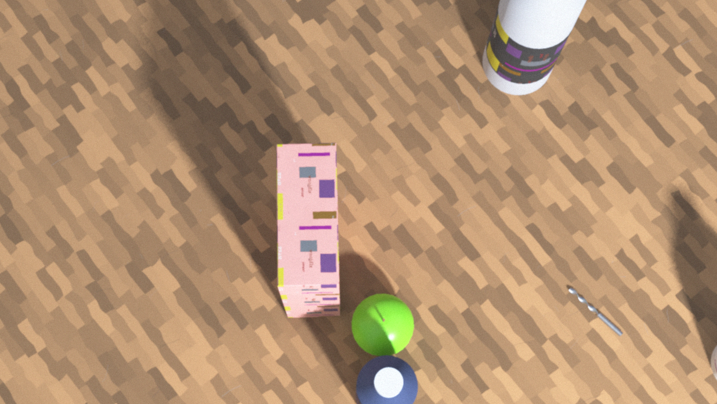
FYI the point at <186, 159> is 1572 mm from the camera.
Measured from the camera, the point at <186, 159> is 1572 mm away.
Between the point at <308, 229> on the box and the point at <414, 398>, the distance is 248 mm.
